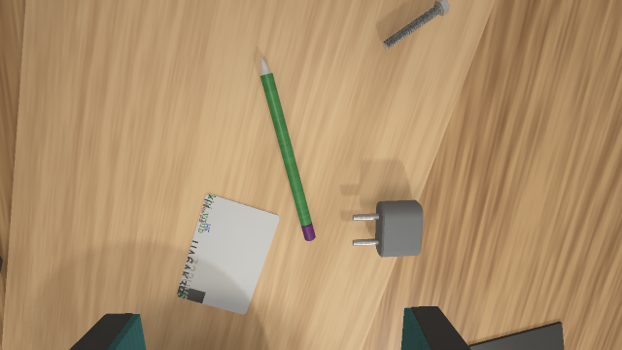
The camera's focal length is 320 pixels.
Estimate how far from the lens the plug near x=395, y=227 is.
Roughly 8.5 inches
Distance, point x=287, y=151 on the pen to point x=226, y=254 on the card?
Roughly 3.5 inches
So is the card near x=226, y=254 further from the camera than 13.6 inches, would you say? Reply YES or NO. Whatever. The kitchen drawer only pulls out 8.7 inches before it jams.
NO
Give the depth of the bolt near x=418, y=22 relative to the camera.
Roughly 7.8 inches
